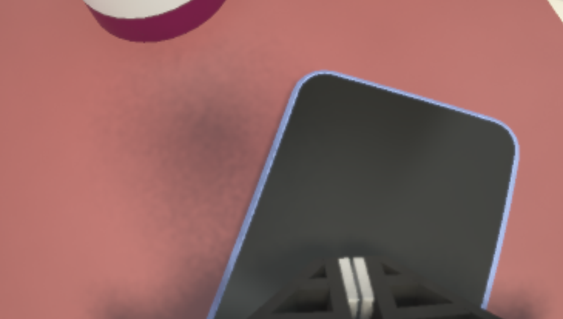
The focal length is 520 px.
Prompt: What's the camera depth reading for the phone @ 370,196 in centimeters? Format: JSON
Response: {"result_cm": 13.6}

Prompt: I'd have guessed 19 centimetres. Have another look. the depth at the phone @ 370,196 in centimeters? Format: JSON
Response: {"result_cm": 13.6}

